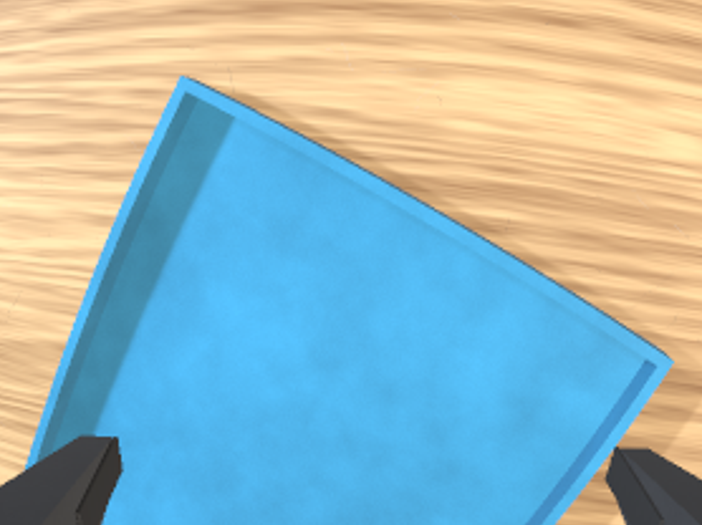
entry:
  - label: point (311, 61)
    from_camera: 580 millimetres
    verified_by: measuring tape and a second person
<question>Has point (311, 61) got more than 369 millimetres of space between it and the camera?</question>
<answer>Yes.</answer>
